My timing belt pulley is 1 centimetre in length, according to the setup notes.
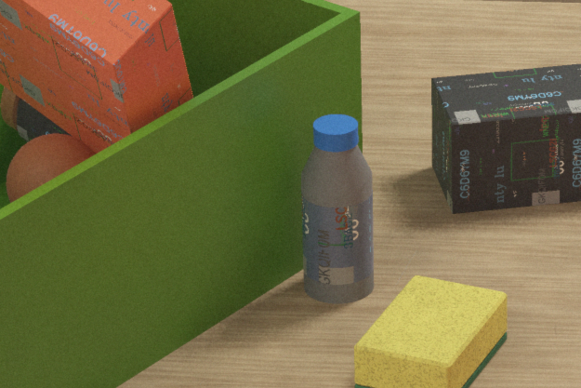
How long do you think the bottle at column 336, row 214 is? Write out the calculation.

Depth ≈ 280.8 cm
Edge pixels: (335, 114), (339, 302)
Size in the image = sqrt((339 - 335)^2 + (302 - 114)^2) = 188 px
Focal length ≈ 4150 px
Actual size = depth * size in the image / focal length = 280.8 * 188 / 4150 = 12.7 cm
